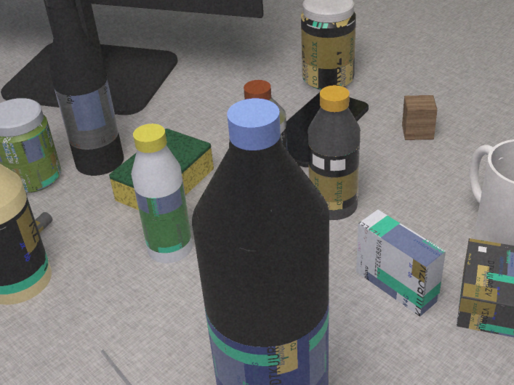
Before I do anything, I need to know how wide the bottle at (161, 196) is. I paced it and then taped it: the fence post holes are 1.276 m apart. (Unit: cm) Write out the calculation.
Distance from the camera ≈ 70.4 cm
Edge pixels: (135, 197), (183, 189)
Size in the image = √((183 - 135)² + (197 - 189)²) = 49 px
Focal length ≈ 710 px
True size = distance from the camera · size in the image / focal length = 70.4 · 49 / 710 = 4.9 cm
